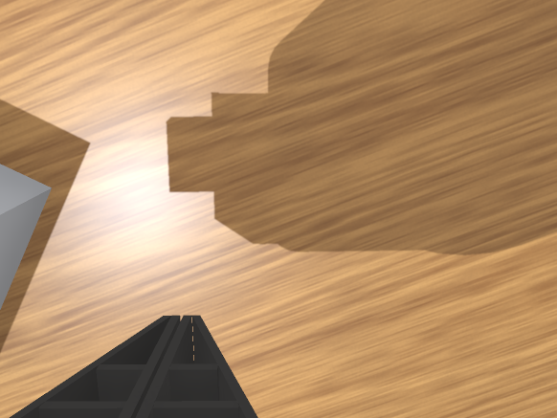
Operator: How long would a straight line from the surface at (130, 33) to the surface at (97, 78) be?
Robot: 1.6 centimeters
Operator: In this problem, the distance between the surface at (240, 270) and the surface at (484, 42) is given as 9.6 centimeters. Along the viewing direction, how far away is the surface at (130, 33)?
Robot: 15.3 centimeters
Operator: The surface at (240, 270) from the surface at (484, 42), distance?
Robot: 9.6 centimeters
